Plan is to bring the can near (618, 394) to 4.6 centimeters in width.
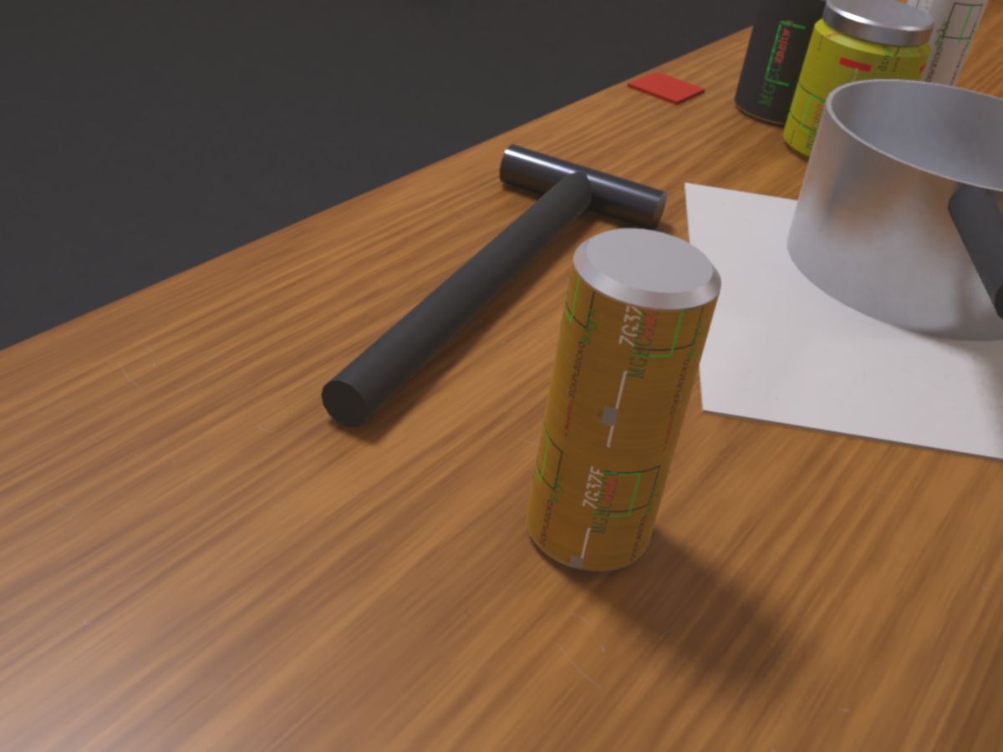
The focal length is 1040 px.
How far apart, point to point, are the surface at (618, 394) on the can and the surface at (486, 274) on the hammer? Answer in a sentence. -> I'd say 21.1 centimeters.
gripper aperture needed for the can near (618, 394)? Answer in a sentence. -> It measures about 5.1 centimeters.
